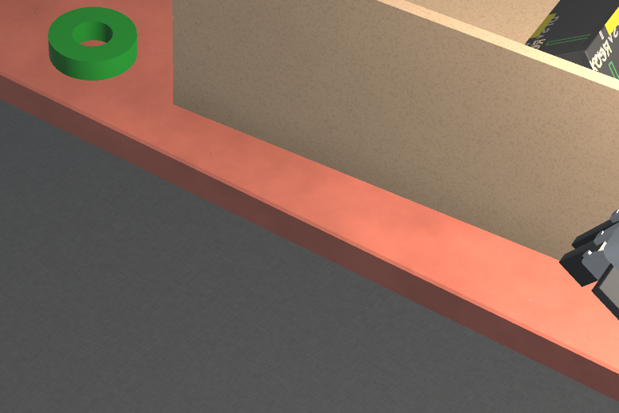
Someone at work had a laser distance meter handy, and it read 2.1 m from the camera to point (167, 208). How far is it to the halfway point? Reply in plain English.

That would be 1.05 m.

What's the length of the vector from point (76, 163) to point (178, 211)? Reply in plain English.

I get 0.13 m.

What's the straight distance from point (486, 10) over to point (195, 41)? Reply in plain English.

0.23 m

